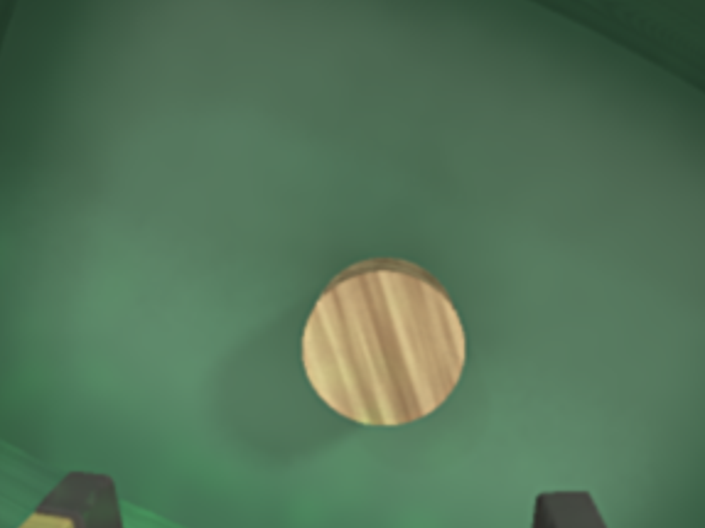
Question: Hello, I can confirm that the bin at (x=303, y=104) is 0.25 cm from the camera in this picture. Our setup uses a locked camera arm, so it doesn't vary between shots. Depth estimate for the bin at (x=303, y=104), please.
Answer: That 0.25 cm doesn't fit this picture. I'd estimate 16.5 cm.

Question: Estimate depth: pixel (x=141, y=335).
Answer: ~18 cm

